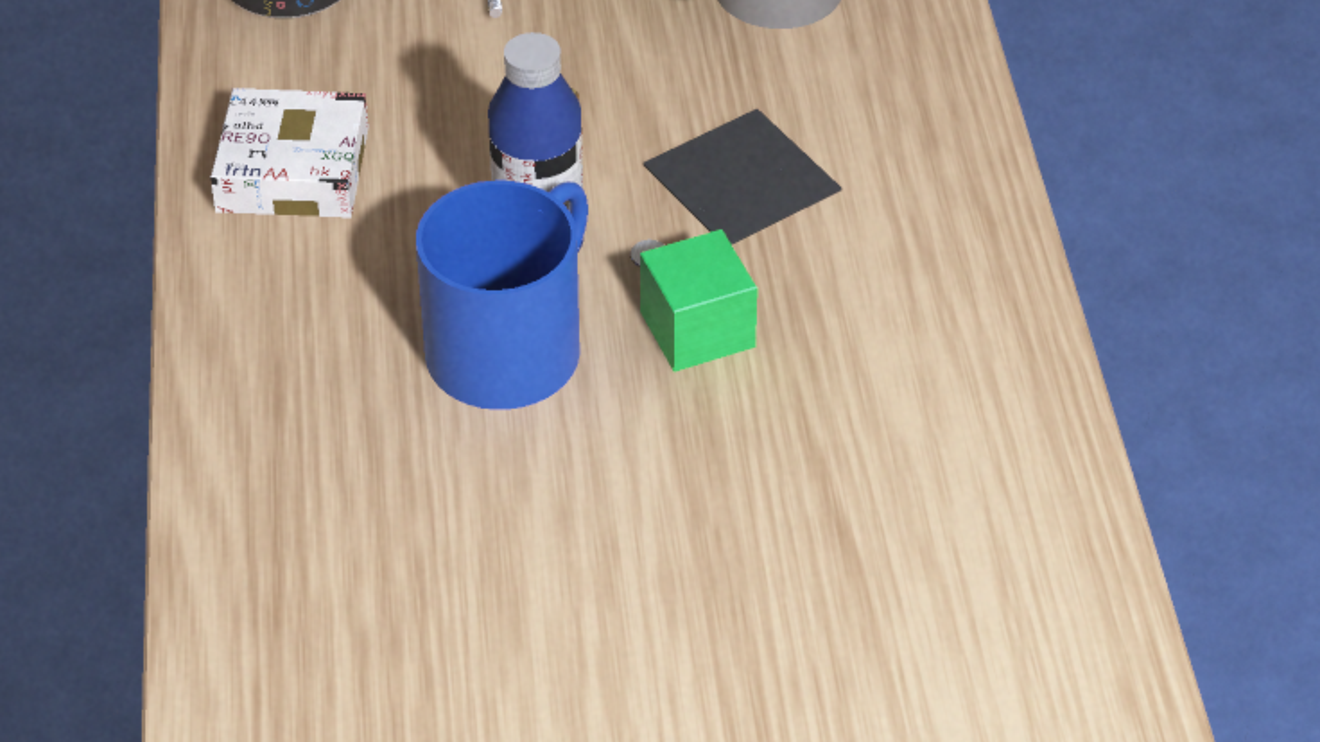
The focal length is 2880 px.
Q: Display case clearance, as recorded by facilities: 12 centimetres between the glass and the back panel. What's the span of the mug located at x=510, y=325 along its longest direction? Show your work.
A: Distance ~ 152.0 cm
Edge pixels: (502, 181), (502, 409)
Size in pixels = 409 - 181 = 228 px
Actual size = distance * size in pixels / focal length = 152.0 * 228 / 2880 = 12.0 cm
